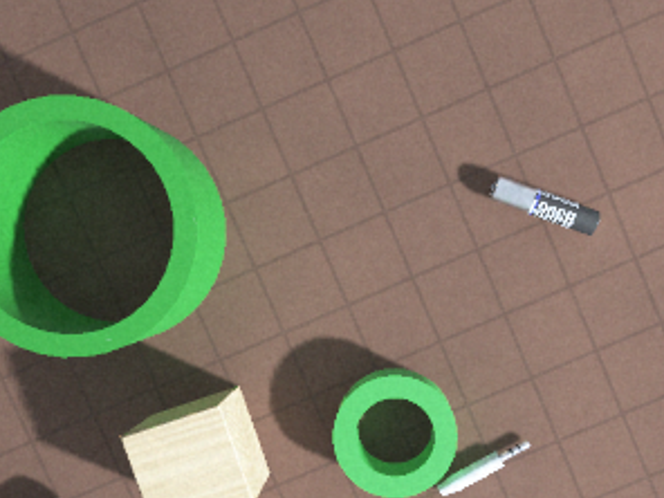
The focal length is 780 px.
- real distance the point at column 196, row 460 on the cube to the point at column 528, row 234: 0.16 metres
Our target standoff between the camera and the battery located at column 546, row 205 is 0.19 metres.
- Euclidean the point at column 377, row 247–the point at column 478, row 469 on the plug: 0.1 metres
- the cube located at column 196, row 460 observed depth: 0.29 metres
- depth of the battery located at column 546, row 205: 0.31 metres
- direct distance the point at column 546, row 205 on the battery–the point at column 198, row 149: 0.14 metres
